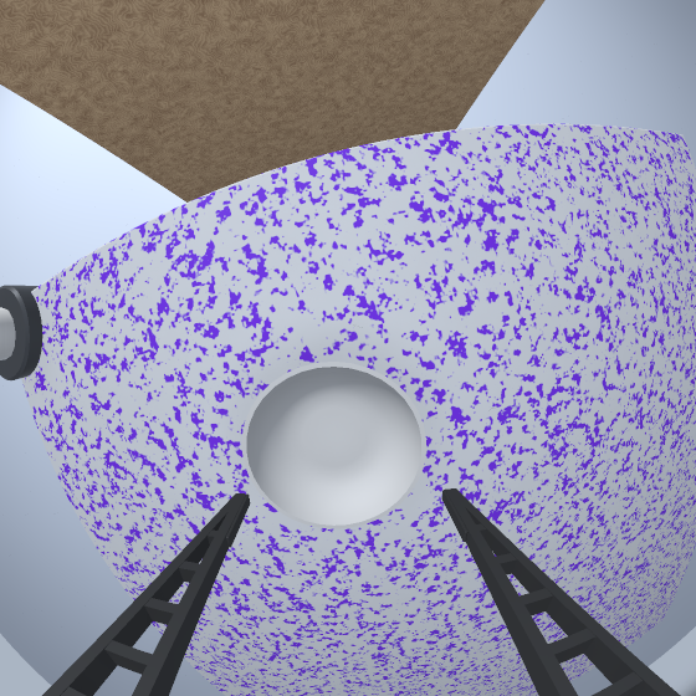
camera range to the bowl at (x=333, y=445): 22.7 cm
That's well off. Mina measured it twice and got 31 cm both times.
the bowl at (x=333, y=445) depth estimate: 31 cm
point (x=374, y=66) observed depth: 64.3 cm
